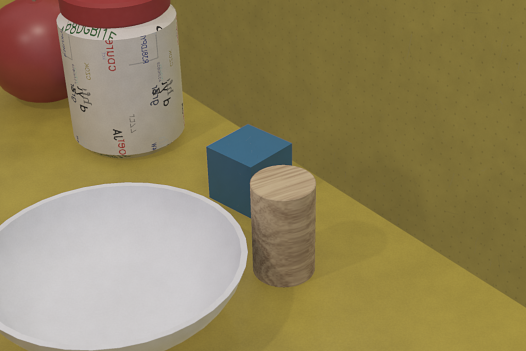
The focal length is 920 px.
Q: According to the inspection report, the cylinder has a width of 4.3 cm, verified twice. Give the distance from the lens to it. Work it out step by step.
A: True size ≈ 4.3 cm (given)
Edge pixels: (251, 226), (315, 226)
Apparent size = 315 - 251 = 64 px
Distance from the camera = focal length * true size / apparent size = 920 * 4.3 / 64 = 61.8 cm
